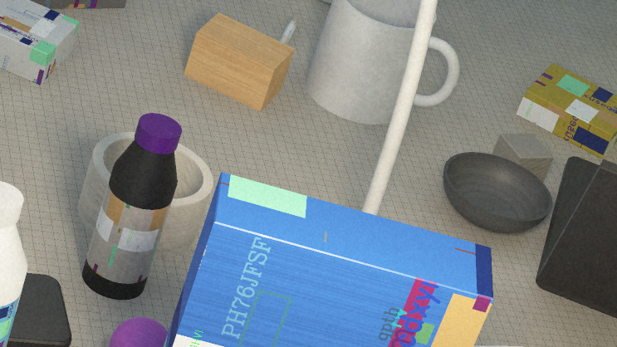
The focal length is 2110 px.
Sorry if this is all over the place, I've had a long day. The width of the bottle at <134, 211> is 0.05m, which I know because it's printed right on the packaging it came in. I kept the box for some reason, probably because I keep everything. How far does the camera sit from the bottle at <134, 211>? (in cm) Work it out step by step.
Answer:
Real size = 5.0 cm (given)
Edge pixels: (104, 196), (166, 215)
Apparent size = √((166 - 104)² + (215 - 196)²) = 65 px
Depth = focal length · real size / apparent size = 2110 · 5.0 / 65 = 162.3 cm
